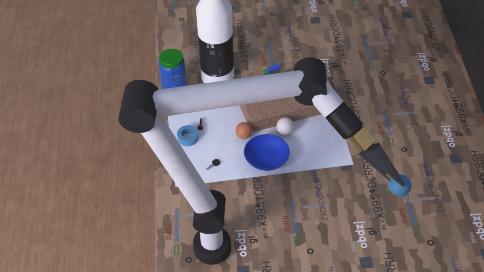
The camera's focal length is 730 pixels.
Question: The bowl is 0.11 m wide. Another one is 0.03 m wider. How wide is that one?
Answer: 0.14 m

